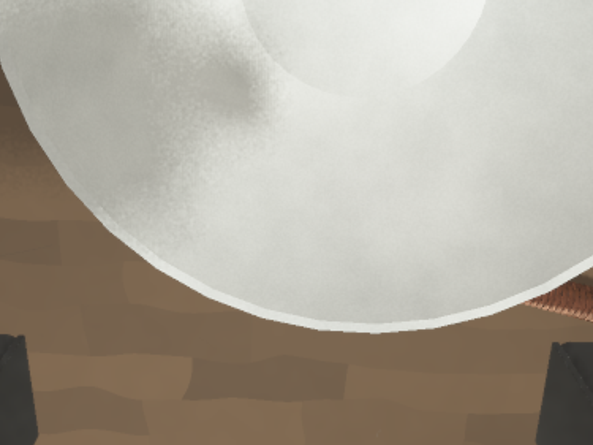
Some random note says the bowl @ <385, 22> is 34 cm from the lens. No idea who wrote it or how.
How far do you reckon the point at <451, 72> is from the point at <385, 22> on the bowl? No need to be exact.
Approximately 3 cm.
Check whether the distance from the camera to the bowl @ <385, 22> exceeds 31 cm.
No.
